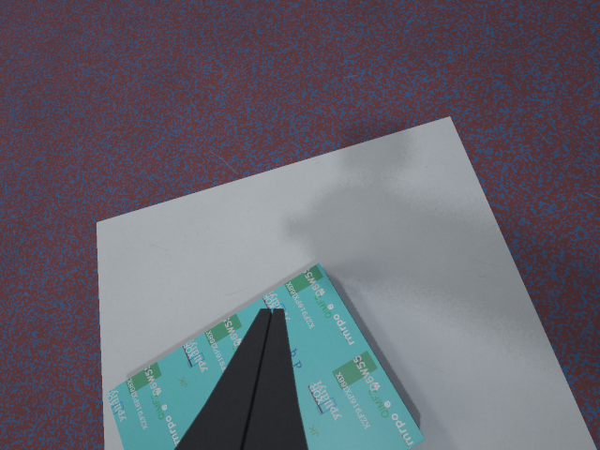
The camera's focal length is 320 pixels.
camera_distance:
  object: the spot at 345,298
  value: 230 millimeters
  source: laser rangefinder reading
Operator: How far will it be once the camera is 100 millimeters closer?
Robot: It works out to 130 millimeters.
